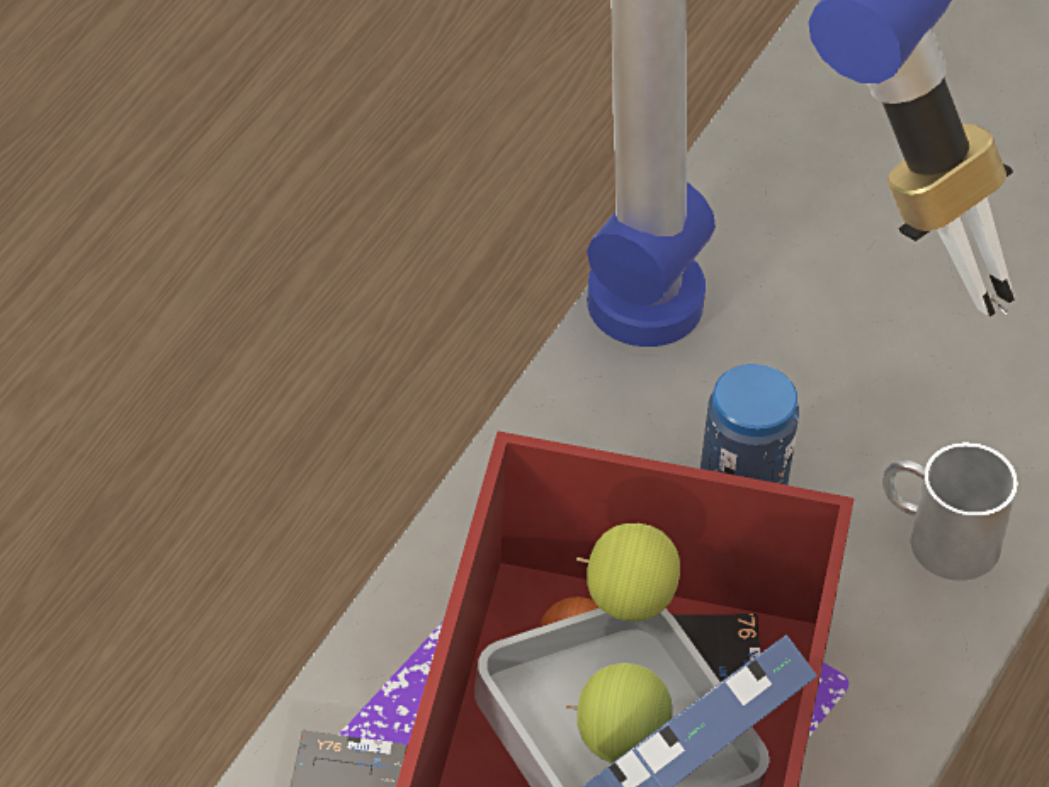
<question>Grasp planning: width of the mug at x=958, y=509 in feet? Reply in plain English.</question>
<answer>For the mug at x=958, y=509, the width is 0.3 ft.</answer>
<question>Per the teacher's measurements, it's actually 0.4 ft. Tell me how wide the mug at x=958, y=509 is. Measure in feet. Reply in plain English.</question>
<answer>In reality, the mug at x=958, y=509 is 0.4 ft wide.</answer>
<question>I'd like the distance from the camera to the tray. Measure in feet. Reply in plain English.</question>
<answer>Measured from the camera, the tray is 11.8 ft away.</answer>
